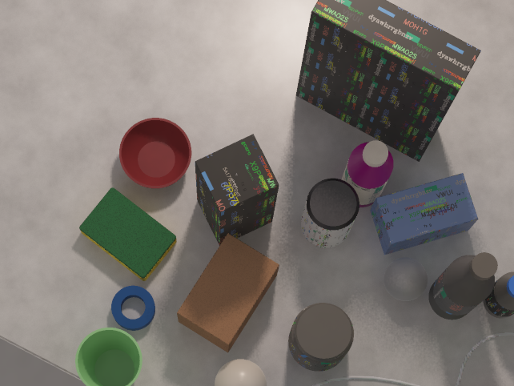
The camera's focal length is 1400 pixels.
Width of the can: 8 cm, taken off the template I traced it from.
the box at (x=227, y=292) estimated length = 16 cm.
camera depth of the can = 218 cm.
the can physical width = 8 cm.
